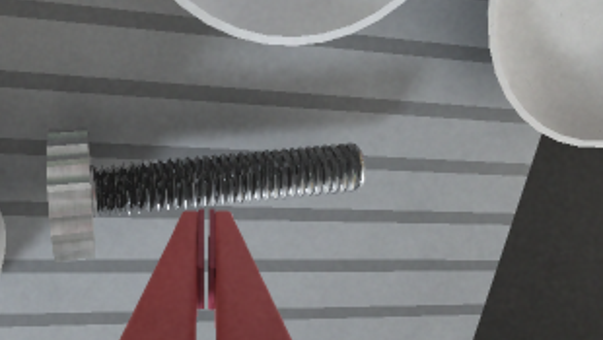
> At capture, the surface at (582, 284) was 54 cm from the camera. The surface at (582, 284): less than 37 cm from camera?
no
